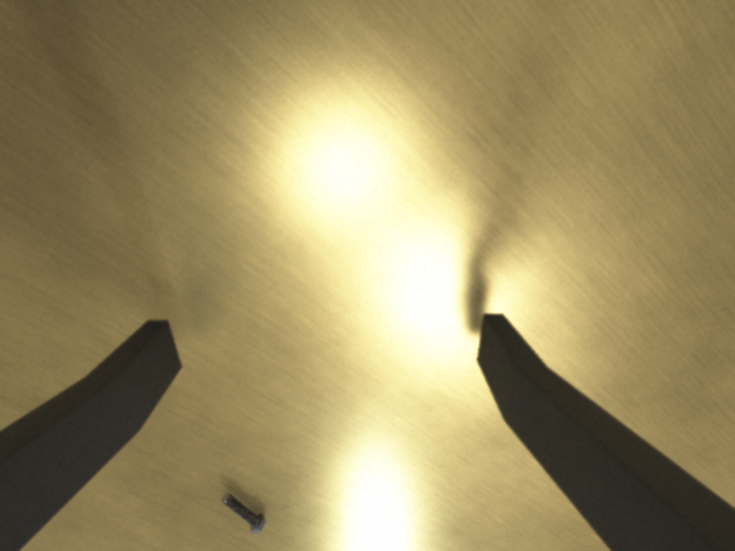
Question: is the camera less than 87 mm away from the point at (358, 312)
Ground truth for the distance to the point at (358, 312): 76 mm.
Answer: yes

